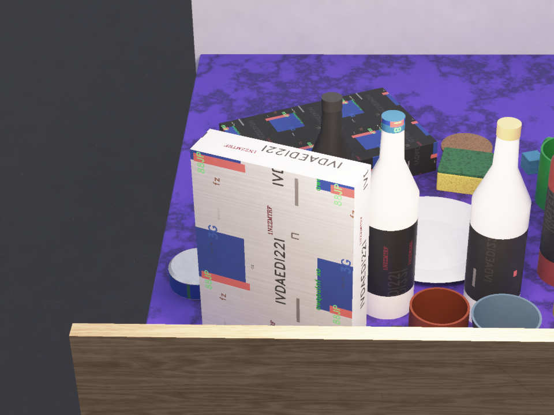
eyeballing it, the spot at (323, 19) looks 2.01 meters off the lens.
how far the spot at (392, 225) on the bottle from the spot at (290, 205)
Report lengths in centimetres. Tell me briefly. Roughly 19 cm.
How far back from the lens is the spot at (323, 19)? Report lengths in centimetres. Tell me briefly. About 227 cm.
